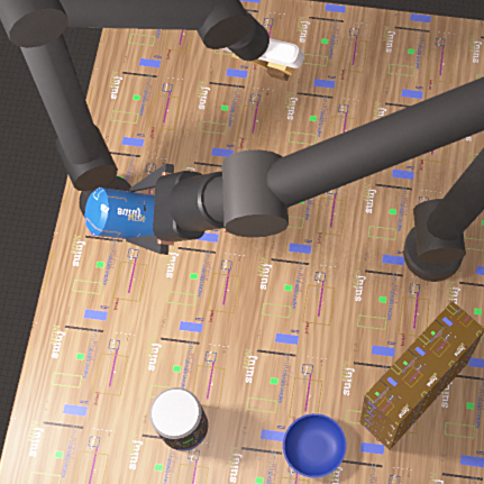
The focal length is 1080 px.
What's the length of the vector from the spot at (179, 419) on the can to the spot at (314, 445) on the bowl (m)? 0.22
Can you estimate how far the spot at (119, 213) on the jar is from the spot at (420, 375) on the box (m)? 0.47
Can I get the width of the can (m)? 0.07
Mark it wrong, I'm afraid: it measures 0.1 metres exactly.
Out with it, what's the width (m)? 0.1
